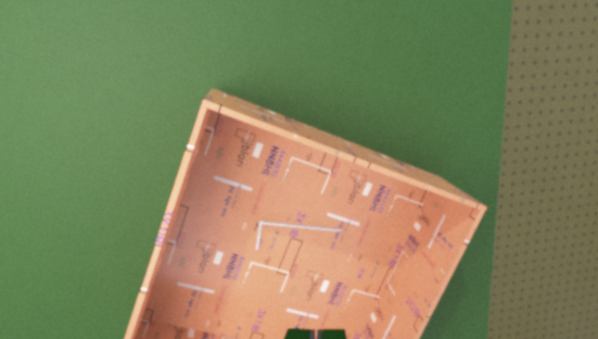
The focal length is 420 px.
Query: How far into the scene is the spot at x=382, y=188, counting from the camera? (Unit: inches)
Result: about 14.4 inches
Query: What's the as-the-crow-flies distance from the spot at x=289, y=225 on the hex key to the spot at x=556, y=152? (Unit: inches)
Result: about 48 inches
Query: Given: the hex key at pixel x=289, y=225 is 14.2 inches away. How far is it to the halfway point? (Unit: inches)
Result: 7.1 inches
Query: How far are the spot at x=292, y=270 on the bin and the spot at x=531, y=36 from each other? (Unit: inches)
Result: about 44.2 inches
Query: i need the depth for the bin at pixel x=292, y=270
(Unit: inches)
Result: about 14.8 inches
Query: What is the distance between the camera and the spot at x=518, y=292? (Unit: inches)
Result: about 54.4 inches
